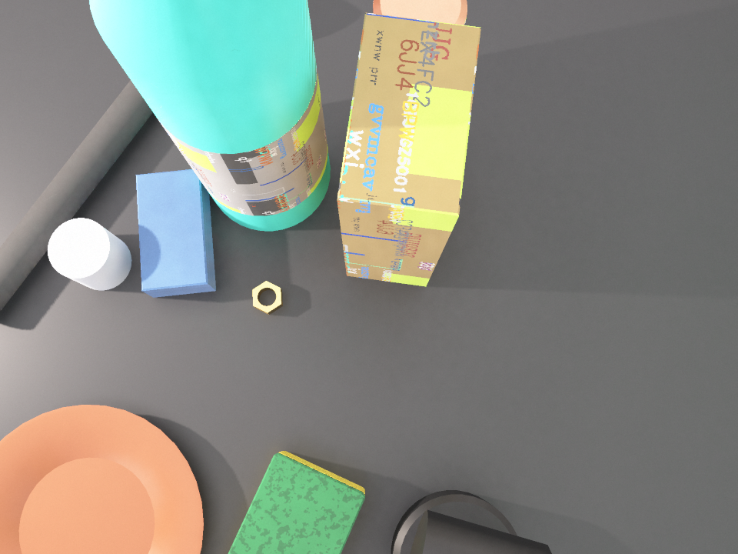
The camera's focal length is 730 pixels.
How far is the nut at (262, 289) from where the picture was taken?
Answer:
0.504 m
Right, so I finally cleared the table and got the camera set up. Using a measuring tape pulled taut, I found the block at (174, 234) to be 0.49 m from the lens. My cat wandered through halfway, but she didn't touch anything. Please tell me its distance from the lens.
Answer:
0.49 m
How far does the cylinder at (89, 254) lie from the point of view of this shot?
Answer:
0.471 m
